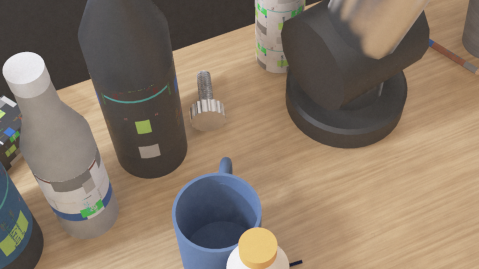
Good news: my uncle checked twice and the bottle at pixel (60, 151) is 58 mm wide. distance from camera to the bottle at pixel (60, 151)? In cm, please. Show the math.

Physical span = 5.8 cm (your figure)
Edges: (26, 161), (90, 127)
Span in pixels = √((90 - 26)² + (161 - 127)²) = 72 px
Focal length ≈ 700 px
Depth = focal length · physical span / span in pixels = 700 · 5.8 / 72 = 56.4 cm
